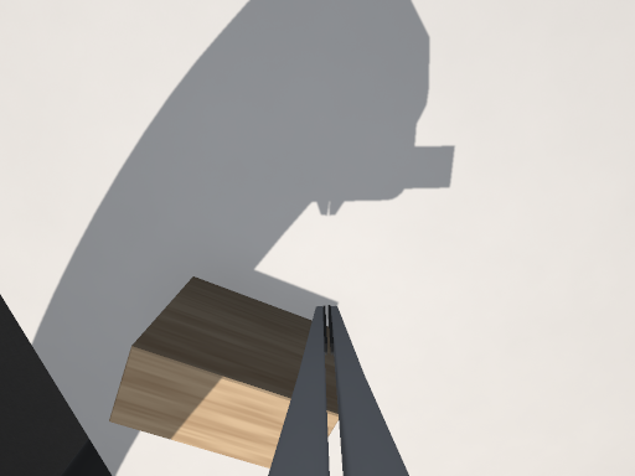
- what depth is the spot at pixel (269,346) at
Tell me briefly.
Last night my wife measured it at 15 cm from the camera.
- It's 15 cm away.
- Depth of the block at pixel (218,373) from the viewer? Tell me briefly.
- 12 cm.
